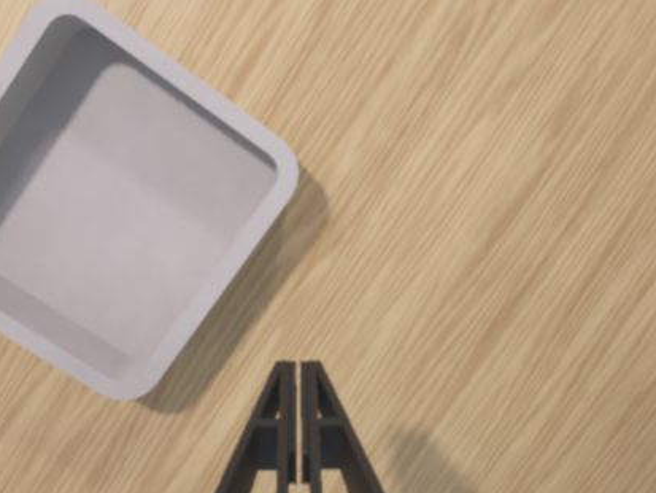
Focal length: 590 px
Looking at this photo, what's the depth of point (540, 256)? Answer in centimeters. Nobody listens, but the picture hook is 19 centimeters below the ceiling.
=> ~26.4 centimeters
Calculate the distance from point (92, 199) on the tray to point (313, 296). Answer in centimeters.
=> ~9.9 centimeters
